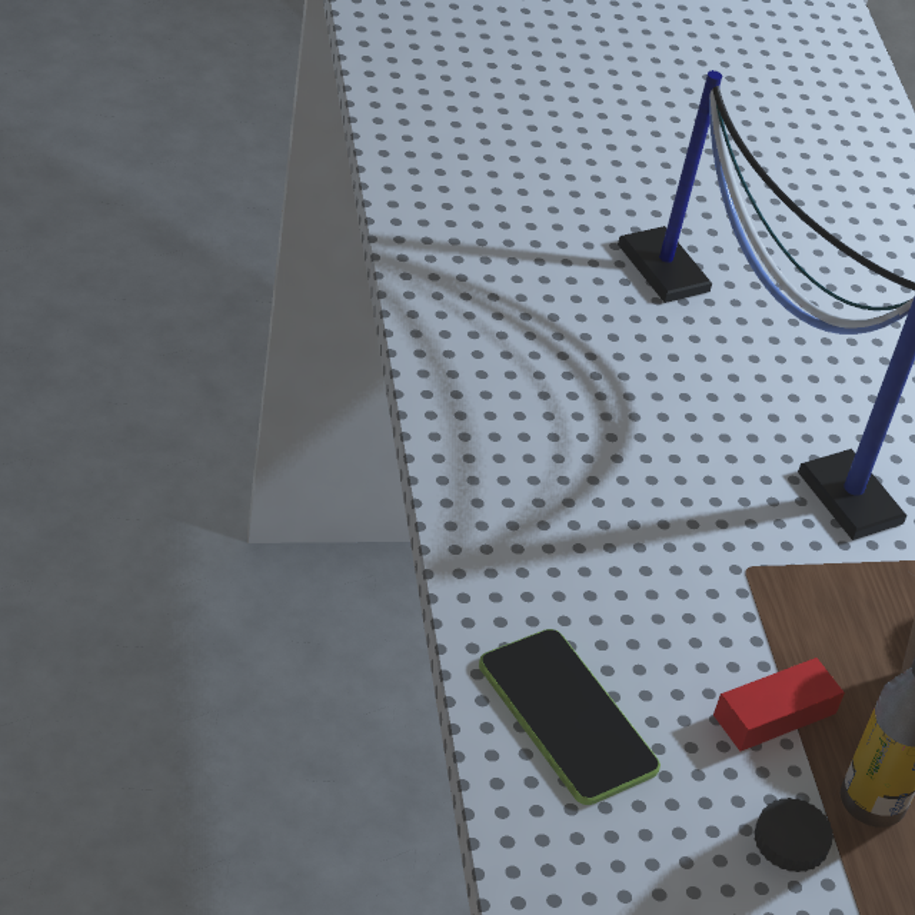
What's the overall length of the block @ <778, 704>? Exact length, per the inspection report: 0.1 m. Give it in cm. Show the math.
Actual size: about 10.0 cm (your figure)
Answer: 10.0 cm
